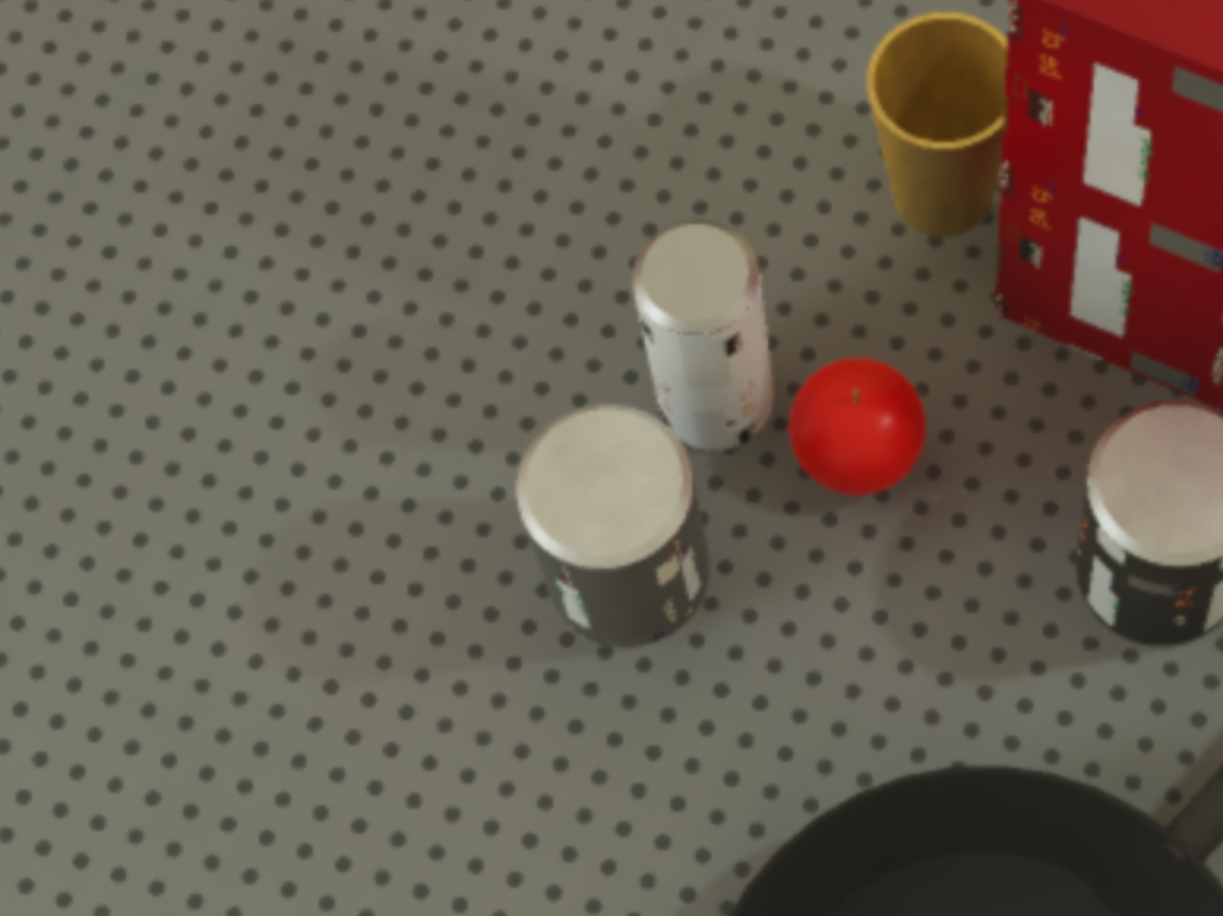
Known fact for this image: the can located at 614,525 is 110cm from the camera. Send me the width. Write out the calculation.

Depth = 110.0 cm (from the question)
Edges: (534, 553), (696, 499)
Size in pixels = √((696 − 534)² + (553 − 499)²) = 171 px
Focal length ≈ 2980 px
Actual size = depth × size in pixels / focal length = 110.0 × 171 / 2980 = 6.3 cm
